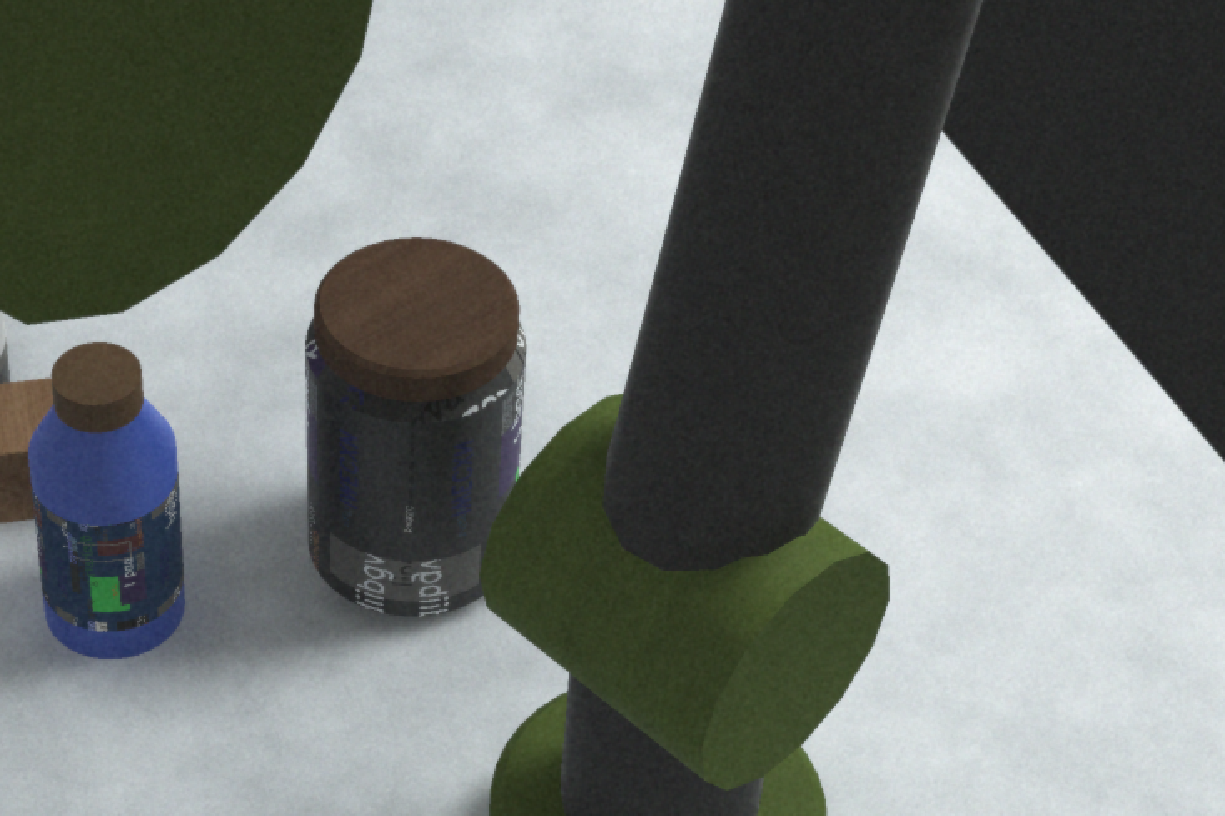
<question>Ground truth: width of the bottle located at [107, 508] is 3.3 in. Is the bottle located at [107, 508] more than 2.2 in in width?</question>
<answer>yes</answer>
